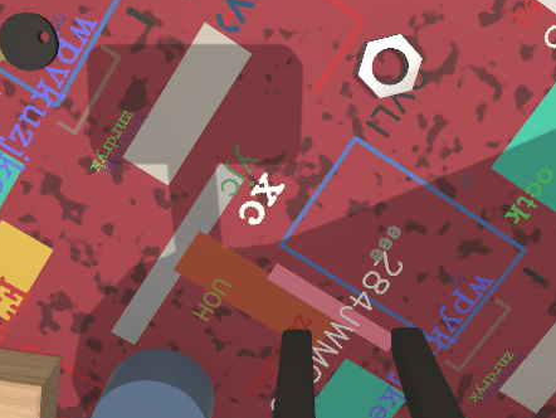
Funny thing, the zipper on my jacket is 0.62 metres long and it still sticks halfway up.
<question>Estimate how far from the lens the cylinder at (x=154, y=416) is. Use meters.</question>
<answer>0.229 metres</answer>
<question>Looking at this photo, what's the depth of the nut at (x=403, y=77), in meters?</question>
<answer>0.206 metres</answer>
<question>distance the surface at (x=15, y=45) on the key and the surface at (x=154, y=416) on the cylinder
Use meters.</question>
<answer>0.142 metres</answer>
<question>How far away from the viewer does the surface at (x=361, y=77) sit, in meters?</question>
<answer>0.204 metres</answer>
